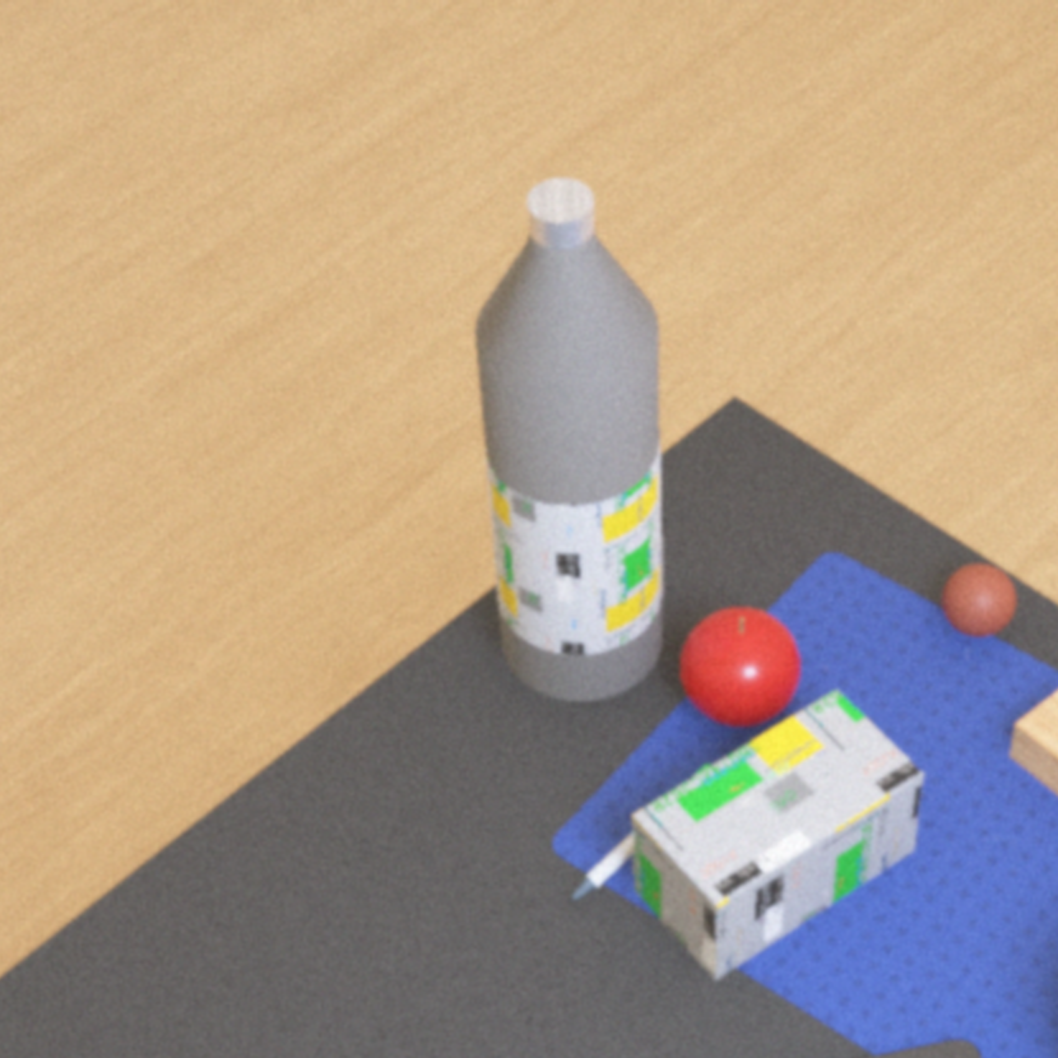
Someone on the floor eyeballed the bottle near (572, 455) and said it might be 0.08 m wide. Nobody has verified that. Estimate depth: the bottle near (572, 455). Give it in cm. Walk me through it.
Actual size ≈ 8.5 cm
Endpoints: (485, 444), (658, 435)
Size in the image = √((658 - 485)² + (444 - 435)²) = 173 px
Focal length ≈ 2500 px
Distance from the camera = focal length × actual size / size in the image = 2500 × 8.5 / 173 = 122.8 cm
